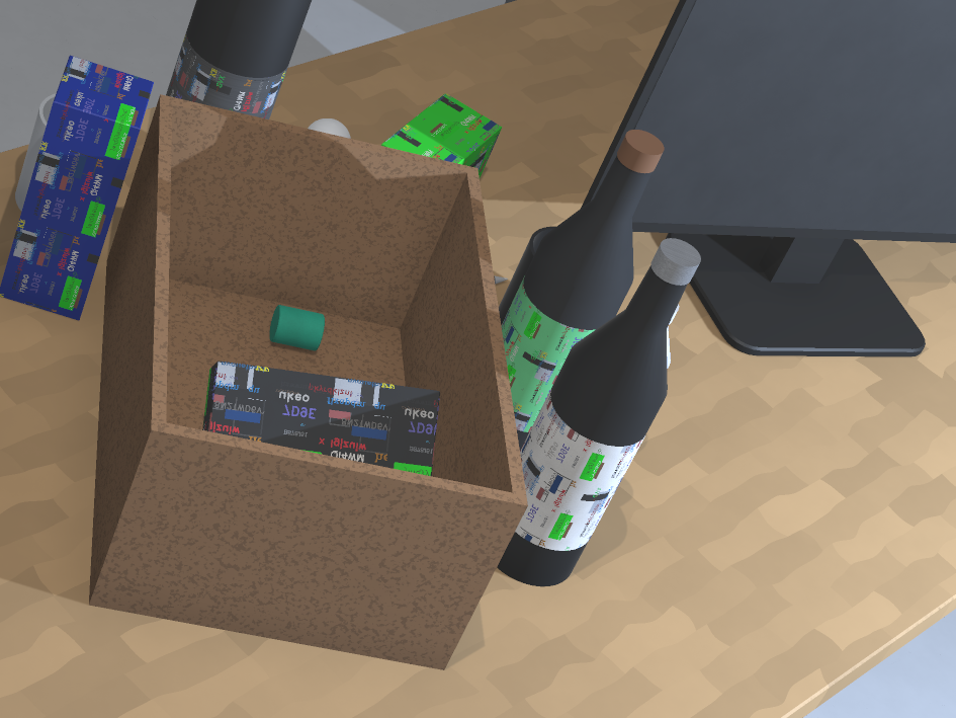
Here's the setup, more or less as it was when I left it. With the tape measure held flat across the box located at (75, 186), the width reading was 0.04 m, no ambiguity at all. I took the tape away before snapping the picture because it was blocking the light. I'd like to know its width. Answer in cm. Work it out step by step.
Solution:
Real span = 4.0 cm (from the question)
So the width is 4.0 cm.
